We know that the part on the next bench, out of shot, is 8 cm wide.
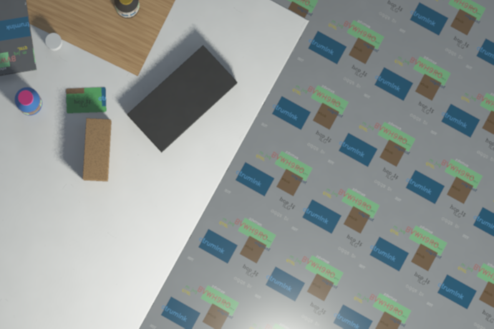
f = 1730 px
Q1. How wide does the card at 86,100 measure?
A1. The width of the card at 86,100 is 5 cm.

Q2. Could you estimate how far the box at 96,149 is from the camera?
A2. The box at 96,149 is at a depth of 365 cm.

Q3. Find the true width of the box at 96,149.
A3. Width-wise, the box at 96,149 comes in at 5 cm.

